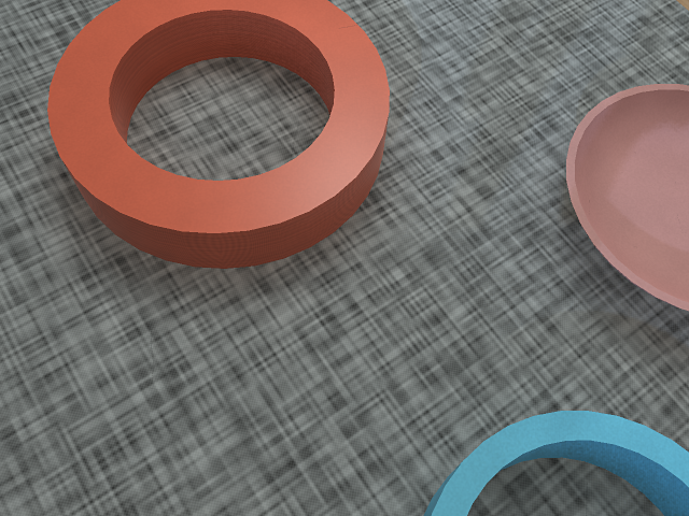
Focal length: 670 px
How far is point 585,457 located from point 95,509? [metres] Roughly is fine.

0.14 m.

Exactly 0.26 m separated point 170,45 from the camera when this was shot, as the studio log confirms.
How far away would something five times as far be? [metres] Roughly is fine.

1.3 m.

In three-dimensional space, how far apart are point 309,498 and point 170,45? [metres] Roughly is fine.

0.17 m.

